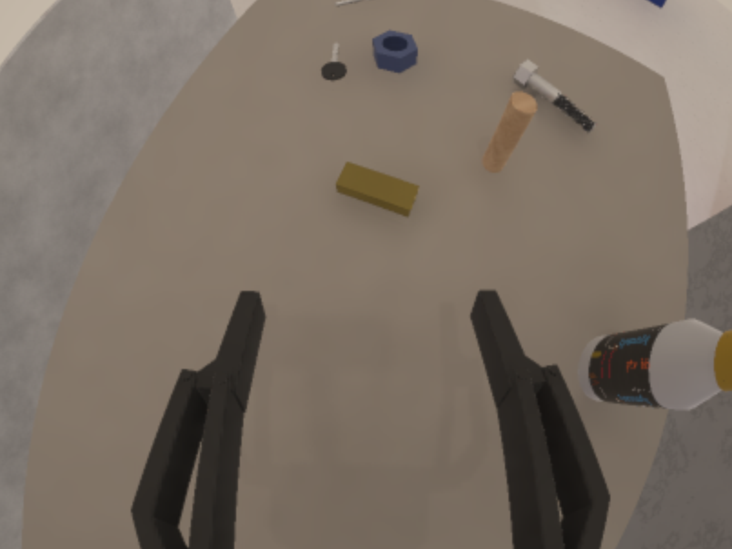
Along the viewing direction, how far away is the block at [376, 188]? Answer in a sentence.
It's about 24.4 centimetres away.
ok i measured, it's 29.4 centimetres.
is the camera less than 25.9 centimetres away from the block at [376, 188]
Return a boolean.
false
